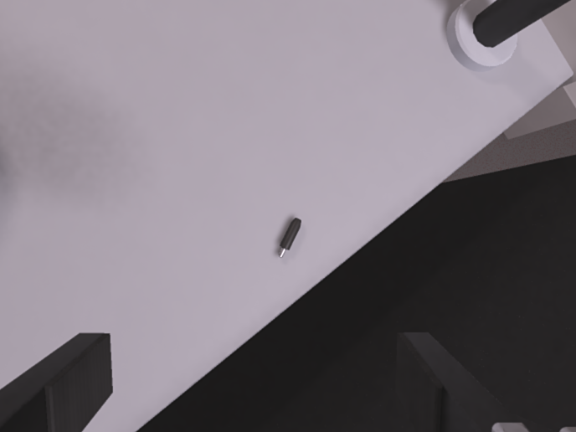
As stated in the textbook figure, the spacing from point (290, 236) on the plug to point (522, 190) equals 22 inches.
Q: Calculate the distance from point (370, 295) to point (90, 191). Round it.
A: 23 inches
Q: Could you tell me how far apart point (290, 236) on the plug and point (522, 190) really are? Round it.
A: 22 inches
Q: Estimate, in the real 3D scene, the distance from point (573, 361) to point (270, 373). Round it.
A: 21 inches
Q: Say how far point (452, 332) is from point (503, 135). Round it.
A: 69 inches
